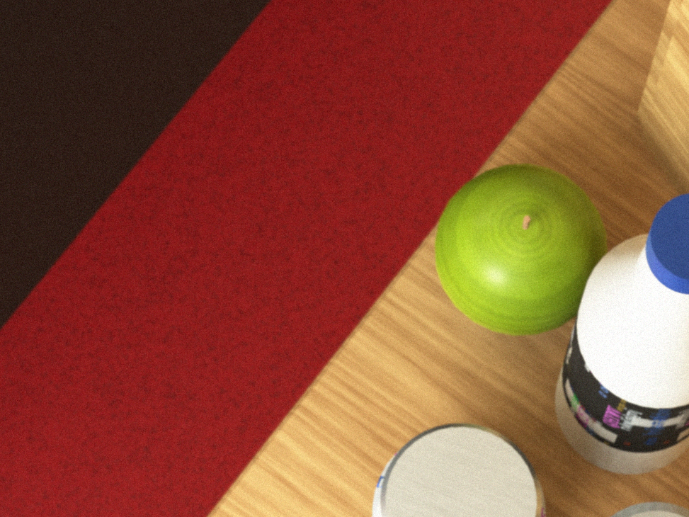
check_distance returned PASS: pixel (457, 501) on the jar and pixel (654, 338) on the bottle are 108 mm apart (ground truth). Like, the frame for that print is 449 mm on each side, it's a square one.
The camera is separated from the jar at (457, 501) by 1043 mm.
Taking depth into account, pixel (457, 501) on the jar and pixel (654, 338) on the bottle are 108 mm apart.
